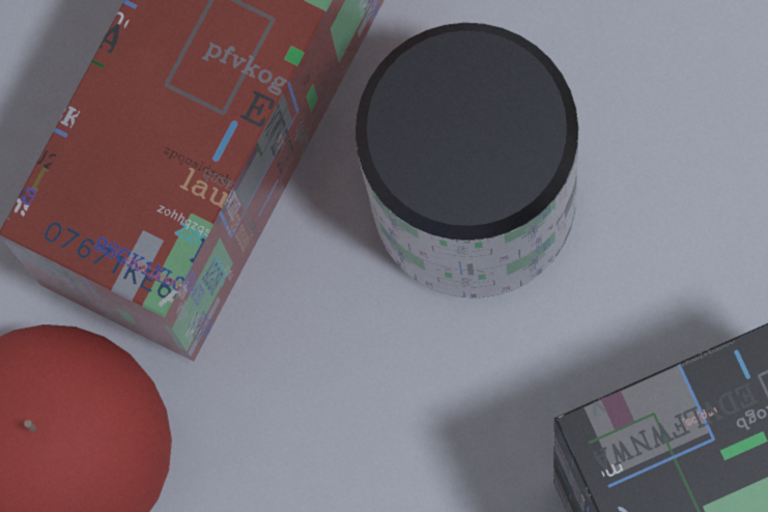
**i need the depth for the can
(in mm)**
1039 mm

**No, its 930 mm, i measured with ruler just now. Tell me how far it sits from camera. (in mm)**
930 mm

